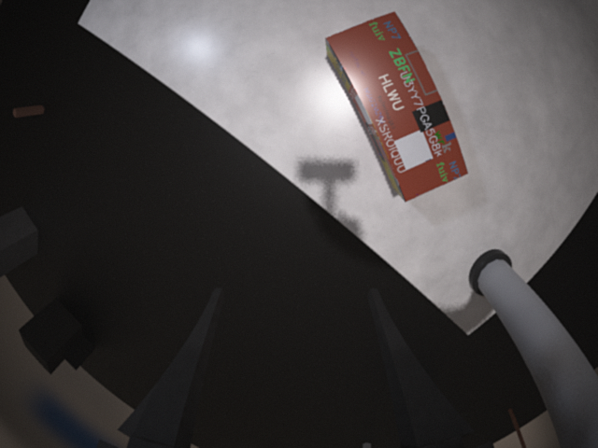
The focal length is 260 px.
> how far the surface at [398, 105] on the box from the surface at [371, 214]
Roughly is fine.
7 inches
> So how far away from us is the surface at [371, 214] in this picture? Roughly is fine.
15 inches
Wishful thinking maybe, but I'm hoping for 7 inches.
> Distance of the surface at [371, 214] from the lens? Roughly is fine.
15 inches
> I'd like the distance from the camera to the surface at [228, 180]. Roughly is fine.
44 inches
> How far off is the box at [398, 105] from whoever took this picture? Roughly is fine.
10 inches
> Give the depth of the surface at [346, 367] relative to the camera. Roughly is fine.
58 inches
